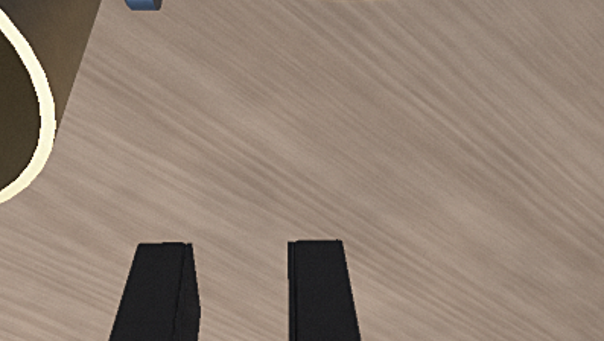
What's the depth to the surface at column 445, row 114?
29.8 centimeters.
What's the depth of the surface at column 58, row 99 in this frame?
16 centimeters.
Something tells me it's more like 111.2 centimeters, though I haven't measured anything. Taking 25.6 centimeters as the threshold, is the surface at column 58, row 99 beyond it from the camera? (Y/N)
N.
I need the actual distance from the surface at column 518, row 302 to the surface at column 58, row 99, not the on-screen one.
30.3 centimeters.
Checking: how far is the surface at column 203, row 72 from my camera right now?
28.2 centimeters.
